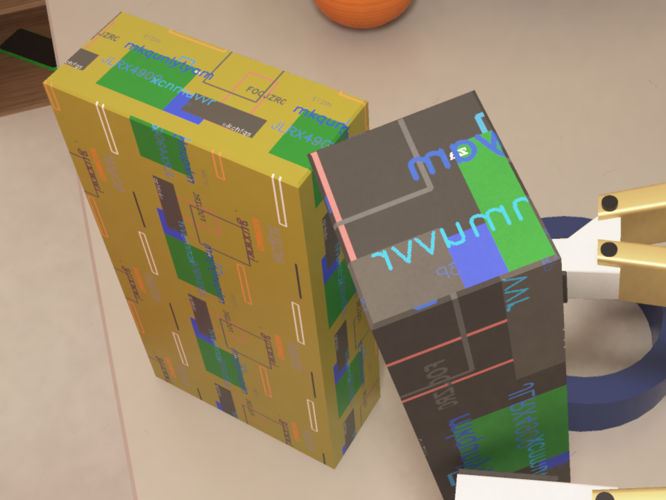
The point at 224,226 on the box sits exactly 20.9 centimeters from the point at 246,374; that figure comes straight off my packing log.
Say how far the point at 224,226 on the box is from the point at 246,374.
20.9 centimeters
